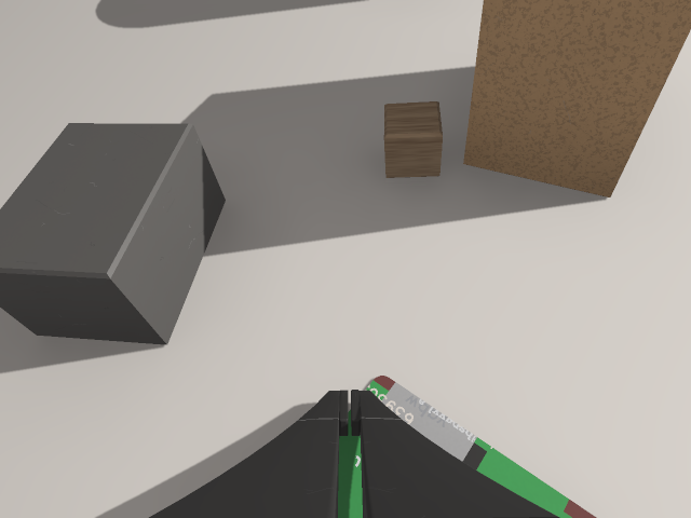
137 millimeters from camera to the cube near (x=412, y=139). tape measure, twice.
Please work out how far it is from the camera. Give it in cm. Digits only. 13.7
